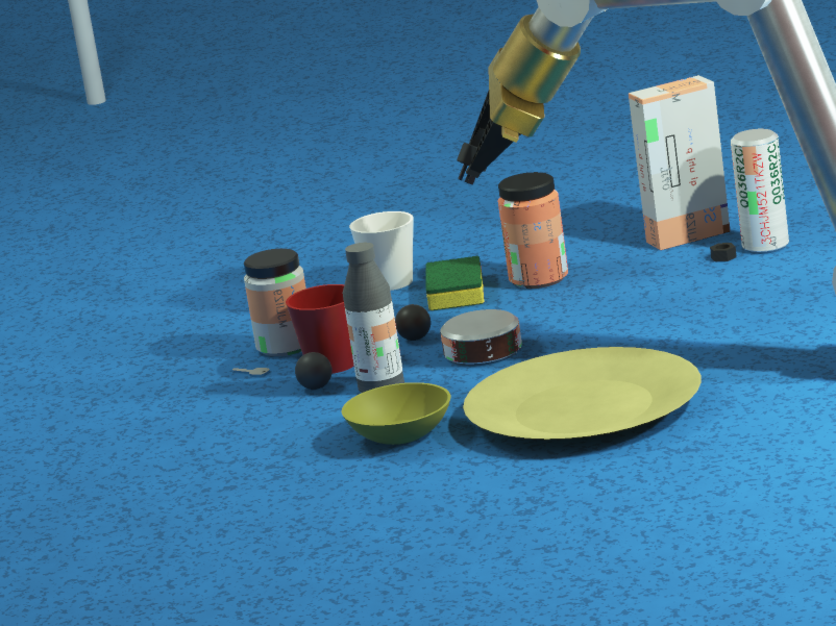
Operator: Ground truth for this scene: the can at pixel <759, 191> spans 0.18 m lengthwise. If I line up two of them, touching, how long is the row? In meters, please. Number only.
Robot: 0.36
